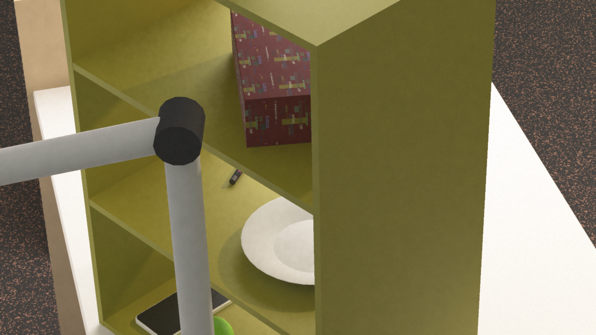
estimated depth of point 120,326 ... 7.8 feet
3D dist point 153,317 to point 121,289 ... 0.2 feet
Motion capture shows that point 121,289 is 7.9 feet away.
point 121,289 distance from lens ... 7.9 feet
